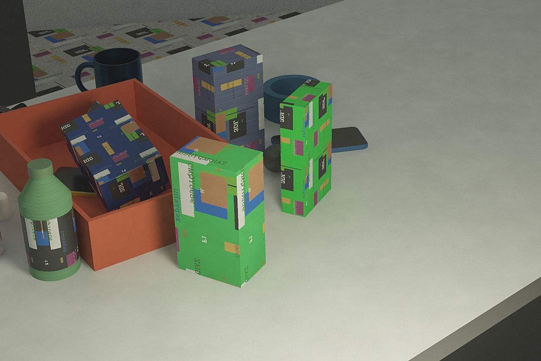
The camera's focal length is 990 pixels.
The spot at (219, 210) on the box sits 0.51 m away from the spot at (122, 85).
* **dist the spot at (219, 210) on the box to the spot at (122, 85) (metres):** 0.51
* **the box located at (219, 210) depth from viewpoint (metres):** 1.21
